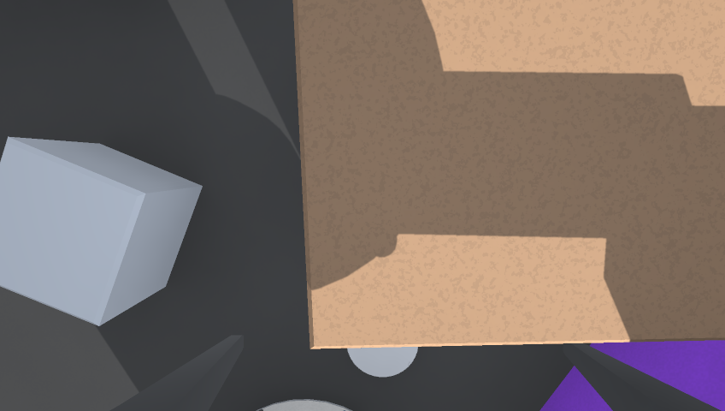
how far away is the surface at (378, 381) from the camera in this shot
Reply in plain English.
Looks like 14.5 centimetres.

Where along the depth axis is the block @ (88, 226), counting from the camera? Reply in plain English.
That's 10.3 centimetres.

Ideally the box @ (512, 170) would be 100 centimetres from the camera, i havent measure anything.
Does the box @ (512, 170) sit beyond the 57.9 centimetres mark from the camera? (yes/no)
no

